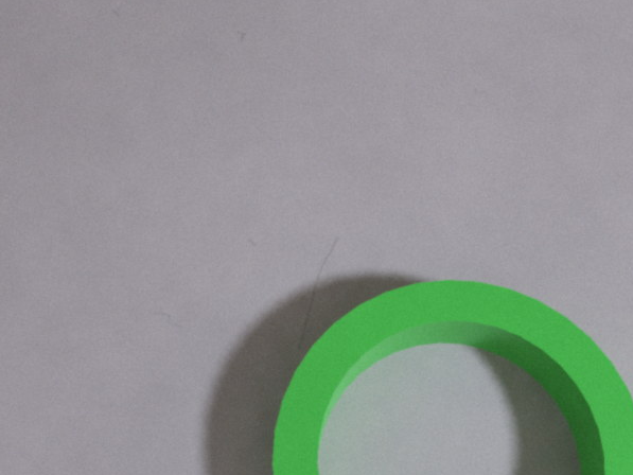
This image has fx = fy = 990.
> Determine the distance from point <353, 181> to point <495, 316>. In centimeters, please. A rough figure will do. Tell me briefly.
A string stretched from point <353, 181> to point <495, 316> would measure 7 centimeters.
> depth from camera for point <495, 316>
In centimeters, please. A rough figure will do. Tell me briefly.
Along the camera's viewing axis, point <495, 316> is 28 centimeters out.
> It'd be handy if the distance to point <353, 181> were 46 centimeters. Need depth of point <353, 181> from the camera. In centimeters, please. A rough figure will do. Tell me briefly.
Measured from the camera, point <353, 181> is 32 centimeters away.
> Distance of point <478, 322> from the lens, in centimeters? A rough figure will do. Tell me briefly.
The camera is separated from point <478, 322> by 27 centimeters.
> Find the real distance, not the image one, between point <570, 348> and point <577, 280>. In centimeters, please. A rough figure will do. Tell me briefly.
A string stretched from point <570, 348> to point <577, 280> would measure 4 centimeters.
